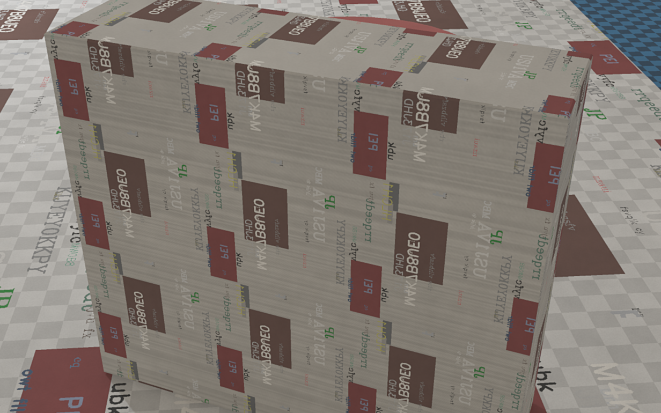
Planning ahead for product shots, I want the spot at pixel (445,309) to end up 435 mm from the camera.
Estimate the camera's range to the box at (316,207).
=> Roughly 333 mm.
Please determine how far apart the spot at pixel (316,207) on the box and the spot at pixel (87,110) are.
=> Somewhere around 105 mm.
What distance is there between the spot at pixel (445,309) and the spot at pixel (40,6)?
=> Around 736 mm.
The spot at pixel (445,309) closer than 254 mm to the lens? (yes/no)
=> No
